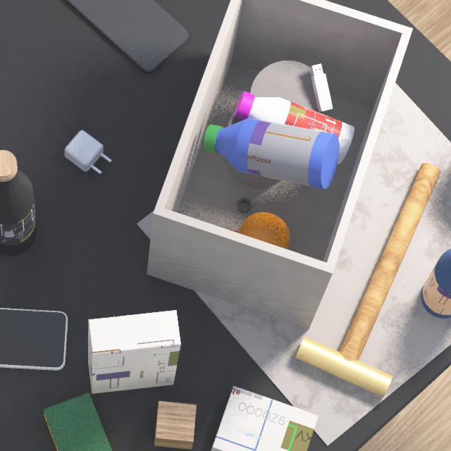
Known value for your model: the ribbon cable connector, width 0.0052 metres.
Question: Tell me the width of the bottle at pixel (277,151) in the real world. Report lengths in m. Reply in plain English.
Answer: Just about 0.06 metres.

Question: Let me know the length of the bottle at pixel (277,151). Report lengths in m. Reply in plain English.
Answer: It's about 0.15 metres long.

